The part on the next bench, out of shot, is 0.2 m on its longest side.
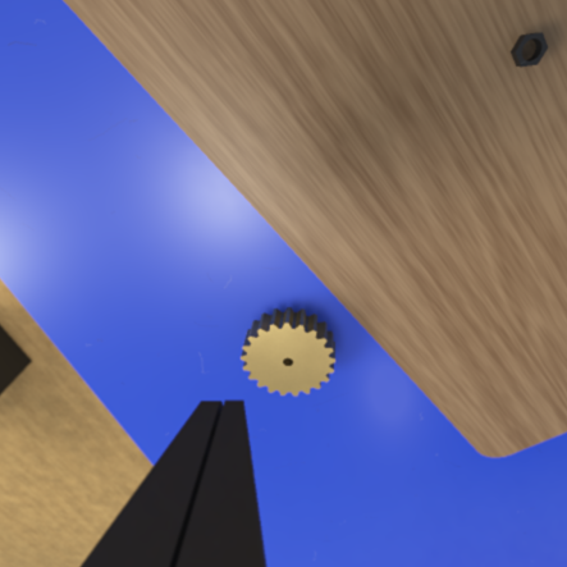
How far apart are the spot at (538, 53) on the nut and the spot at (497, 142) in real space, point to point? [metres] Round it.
0.03 m
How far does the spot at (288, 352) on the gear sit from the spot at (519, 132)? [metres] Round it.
0.14 m
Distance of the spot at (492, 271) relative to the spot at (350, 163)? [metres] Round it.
0.09 m
